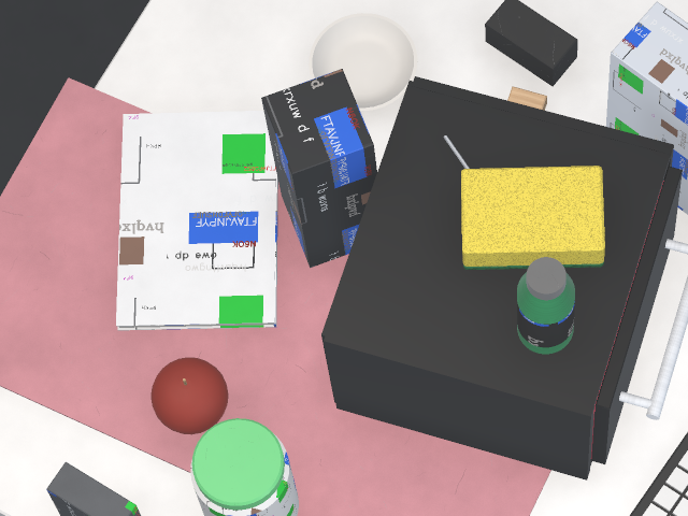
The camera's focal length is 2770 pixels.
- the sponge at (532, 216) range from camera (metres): 2.19
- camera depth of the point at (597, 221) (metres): 2.18
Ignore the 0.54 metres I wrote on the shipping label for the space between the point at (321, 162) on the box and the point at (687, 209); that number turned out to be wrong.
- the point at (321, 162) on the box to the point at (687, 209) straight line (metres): 0.36
